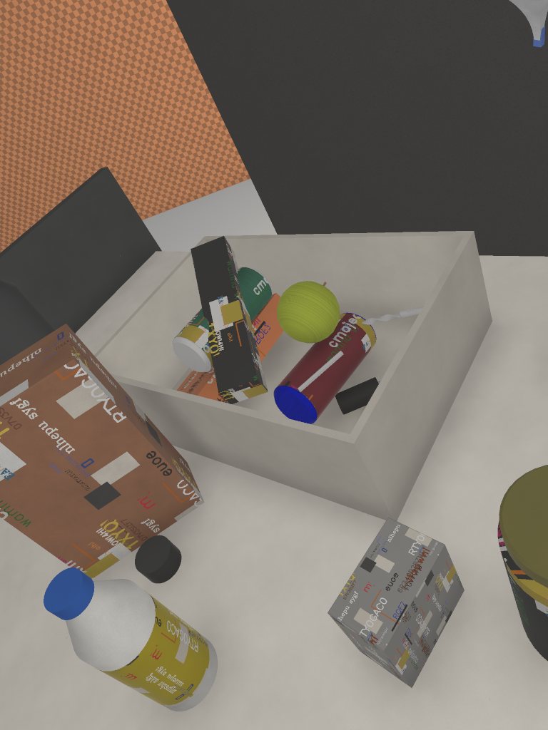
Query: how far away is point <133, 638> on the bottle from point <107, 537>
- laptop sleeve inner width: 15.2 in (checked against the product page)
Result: About 7.7 in.
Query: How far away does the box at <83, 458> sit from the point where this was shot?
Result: About 19.7 in.
